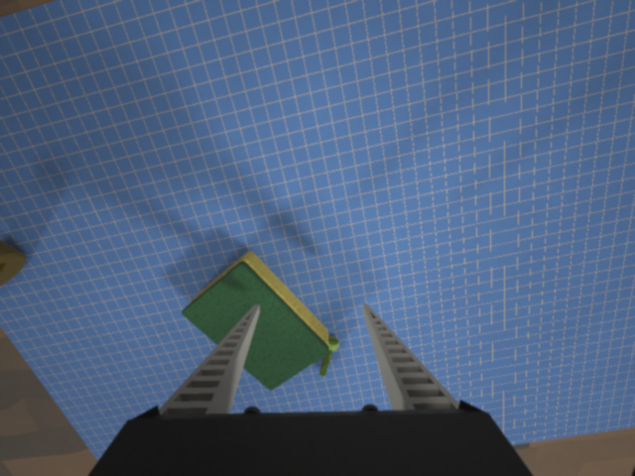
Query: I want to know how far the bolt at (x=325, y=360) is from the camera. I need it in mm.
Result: ~203 mm
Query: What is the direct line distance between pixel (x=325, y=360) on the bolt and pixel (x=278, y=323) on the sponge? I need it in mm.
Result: ~62 mm
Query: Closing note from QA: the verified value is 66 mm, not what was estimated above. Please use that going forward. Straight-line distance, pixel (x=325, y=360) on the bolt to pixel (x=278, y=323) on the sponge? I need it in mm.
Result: 66 mm
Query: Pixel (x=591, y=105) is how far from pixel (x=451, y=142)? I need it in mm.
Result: ~92 mm
